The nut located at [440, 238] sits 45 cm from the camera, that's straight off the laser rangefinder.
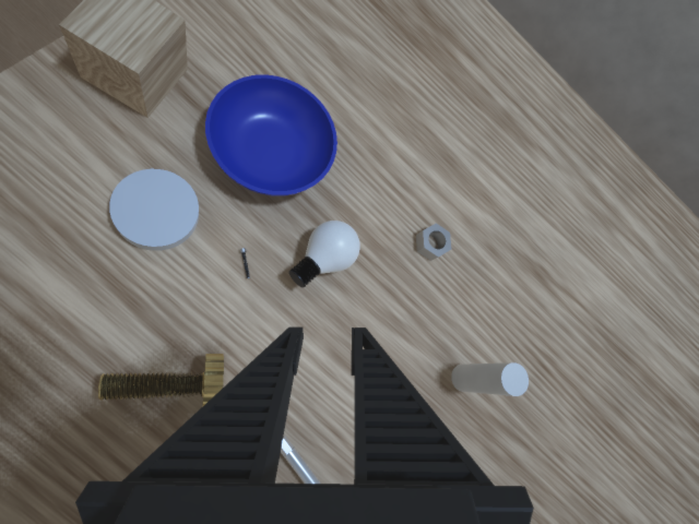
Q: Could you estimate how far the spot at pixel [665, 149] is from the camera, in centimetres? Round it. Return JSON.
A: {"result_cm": 70}
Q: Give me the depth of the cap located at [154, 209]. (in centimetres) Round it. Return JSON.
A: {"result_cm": 36}
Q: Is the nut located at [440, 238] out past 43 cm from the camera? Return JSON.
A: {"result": true}
